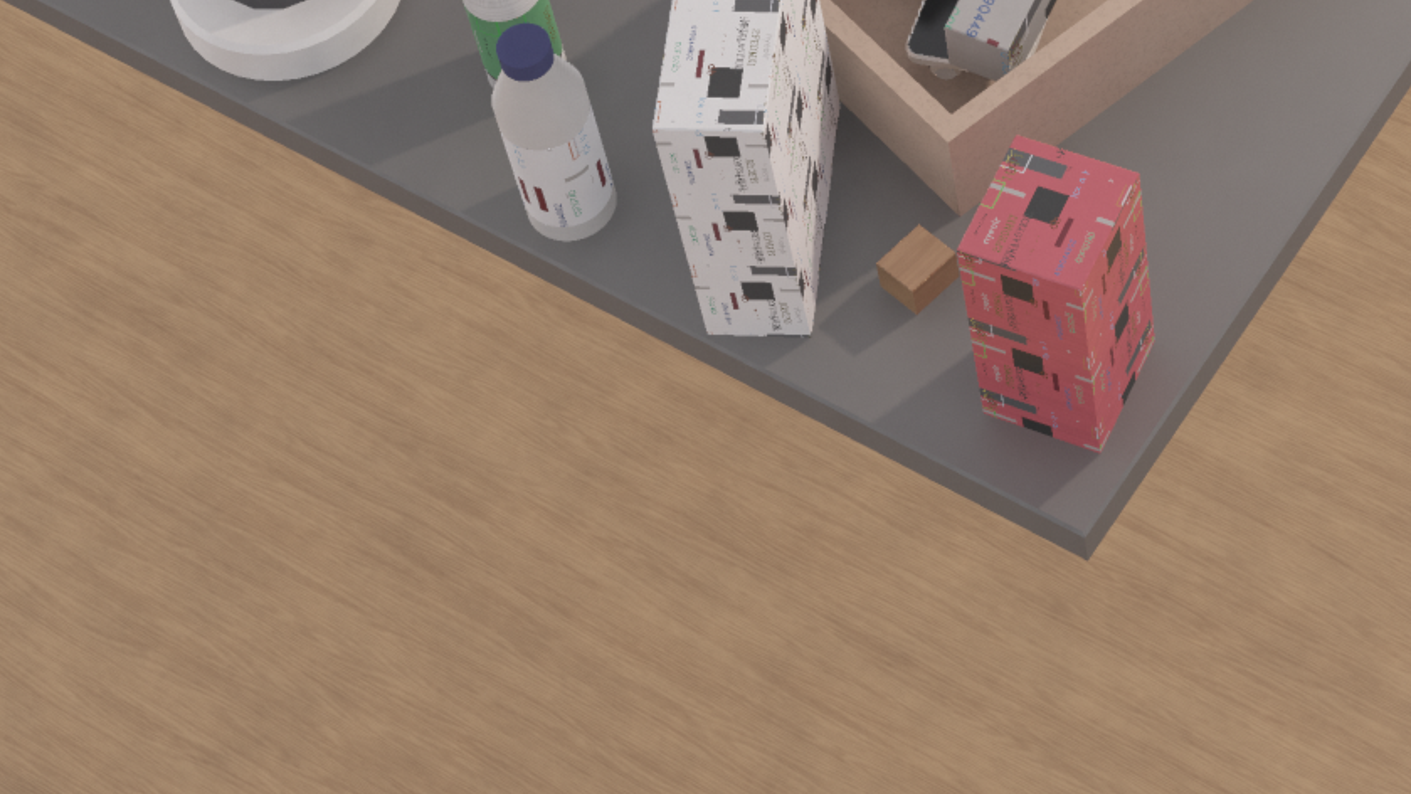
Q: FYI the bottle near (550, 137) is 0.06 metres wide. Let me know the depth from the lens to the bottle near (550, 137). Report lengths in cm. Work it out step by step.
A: Real span: about 6.0 cm (as stated)
Edge pixels: (506, 144), (594, 117)
Apparent span = sqrt((594 - 506)^2 + (144 - 117)^2) = 92 px
Focal length: about 3980 px
Depth = focal length * real span / apparent span = 3980 * 6.0 / 92 = 259.6 cm
